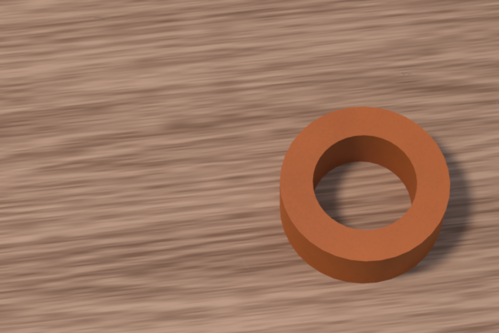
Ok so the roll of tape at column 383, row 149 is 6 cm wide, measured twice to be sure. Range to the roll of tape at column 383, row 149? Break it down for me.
Physical span ≈ 6.0 cm (your figure)
Opposite edges: (280, 173), (443, 216)
Span in the image = sqrt((443 - 280)^2 + (216 - 173)^2) = 169 px
Focal length ≈ 1390 px
Depth = focal length * physical span / span in the image = 1390 * 6.0 / 169 = 49.3 cm
